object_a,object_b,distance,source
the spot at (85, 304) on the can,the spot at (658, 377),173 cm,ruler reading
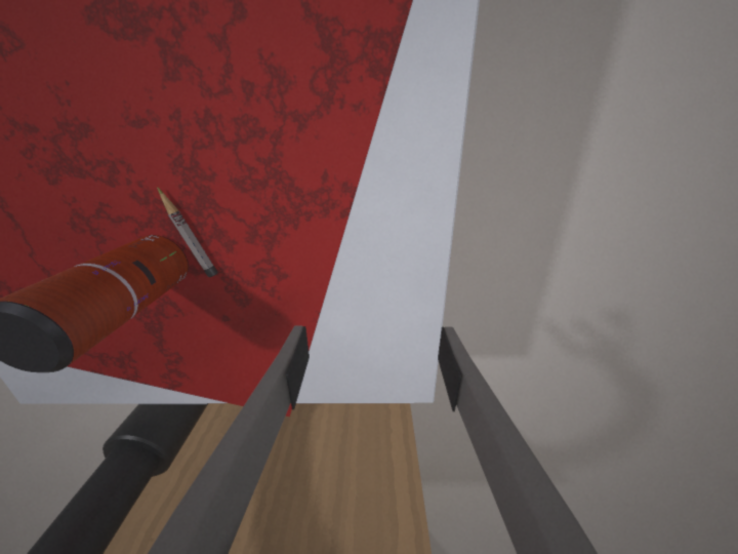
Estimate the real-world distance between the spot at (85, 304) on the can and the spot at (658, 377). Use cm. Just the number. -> 173
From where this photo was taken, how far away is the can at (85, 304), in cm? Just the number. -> 18.9
